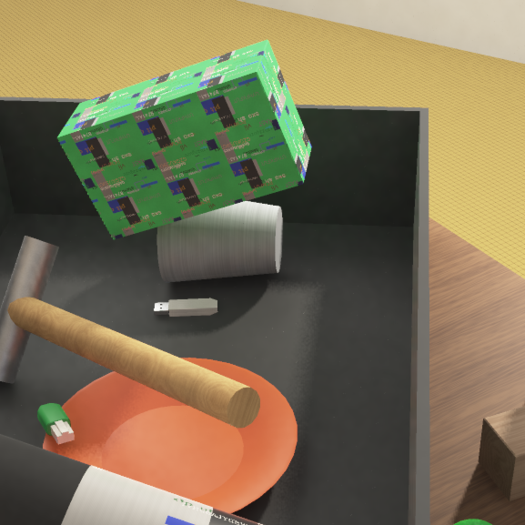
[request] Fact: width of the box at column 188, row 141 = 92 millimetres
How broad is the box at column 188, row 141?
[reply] 92 millimetres
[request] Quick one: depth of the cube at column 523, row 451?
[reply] 586 millimetres
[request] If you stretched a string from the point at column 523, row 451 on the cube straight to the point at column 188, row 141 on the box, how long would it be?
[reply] 283 millimetres
